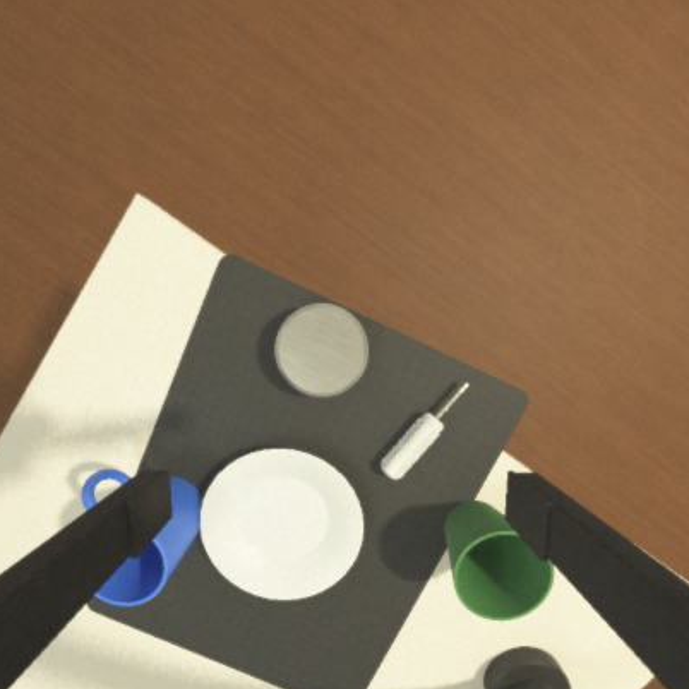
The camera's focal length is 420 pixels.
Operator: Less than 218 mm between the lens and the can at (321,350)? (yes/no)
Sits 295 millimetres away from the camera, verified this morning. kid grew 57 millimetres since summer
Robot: No.
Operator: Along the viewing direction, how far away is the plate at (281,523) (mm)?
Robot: Approximately 329 mm.
